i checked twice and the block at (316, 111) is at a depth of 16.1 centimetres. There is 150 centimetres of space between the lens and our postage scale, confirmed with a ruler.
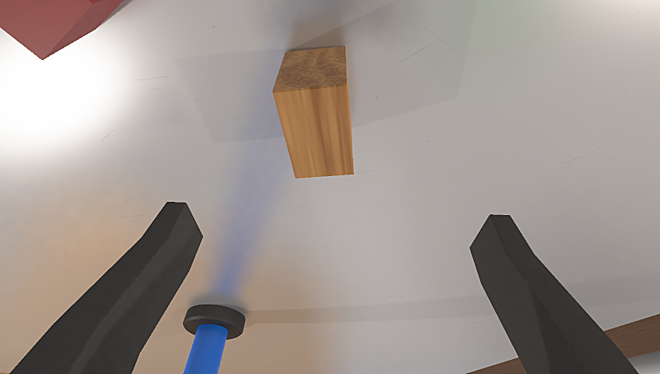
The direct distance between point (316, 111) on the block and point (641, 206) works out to 32.5 centimetres.
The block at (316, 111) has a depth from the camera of 16.1 centimetres.
